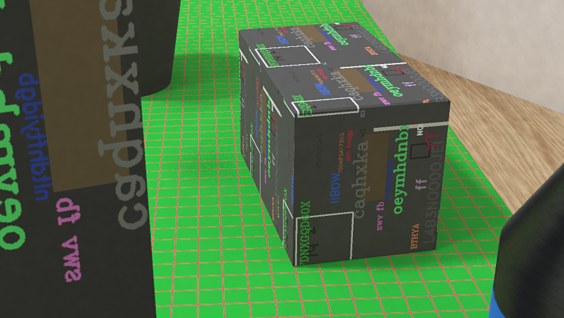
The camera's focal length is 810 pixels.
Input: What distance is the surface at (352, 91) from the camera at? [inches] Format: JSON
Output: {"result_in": 13.7}
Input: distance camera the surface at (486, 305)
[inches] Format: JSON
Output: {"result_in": 13.1}
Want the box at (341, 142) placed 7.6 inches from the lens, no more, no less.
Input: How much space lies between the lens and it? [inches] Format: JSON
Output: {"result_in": 13.2}
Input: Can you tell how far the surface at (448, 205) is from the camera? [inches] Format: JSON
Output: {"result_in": 16.1}
